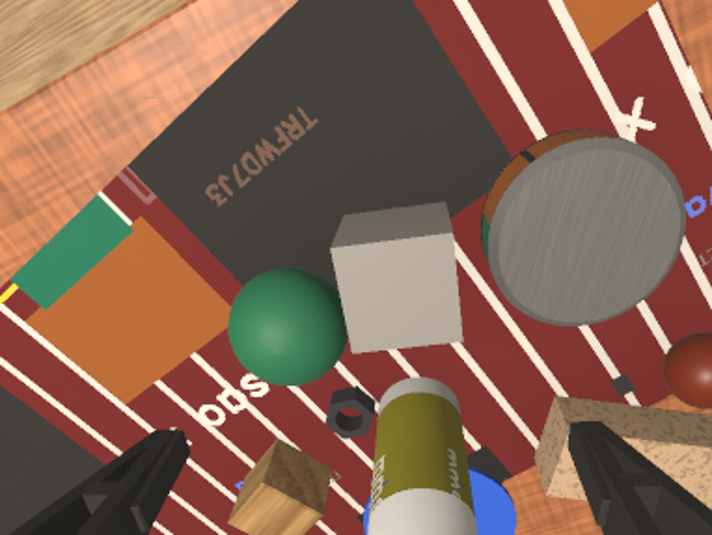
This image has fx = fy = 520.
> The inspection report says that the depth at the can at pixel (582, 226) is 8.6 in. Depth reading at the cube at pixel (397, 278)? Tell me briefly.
8.6 in.
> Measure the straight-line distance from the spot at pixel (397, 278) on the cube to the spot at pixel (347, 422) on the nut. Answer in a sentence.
I get 4.8 in.
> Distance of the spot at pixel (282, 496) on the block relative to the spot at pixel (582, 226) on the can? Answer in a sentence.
It comes to 8.3 in.
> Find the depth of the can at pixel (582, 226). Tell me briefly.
Based on your figure, 8.6 in.
